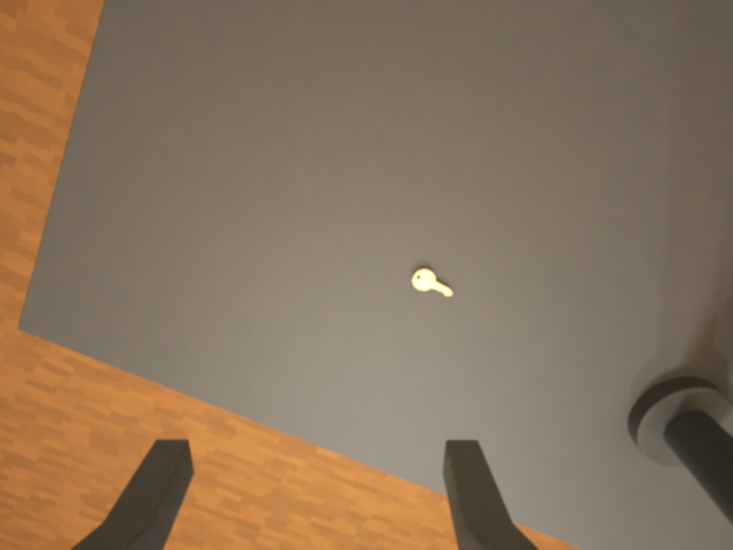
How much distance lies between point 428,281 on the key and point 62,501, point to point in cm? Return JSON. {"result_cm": 189}
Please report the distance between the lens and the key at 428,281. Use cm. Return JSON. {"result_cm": 39}
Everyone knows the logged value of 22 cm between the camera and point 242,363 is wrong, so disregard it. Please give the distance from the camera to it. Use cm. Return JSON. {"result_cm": 42.2}
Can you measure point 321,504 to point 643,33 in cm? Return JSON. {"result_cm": 172.4}
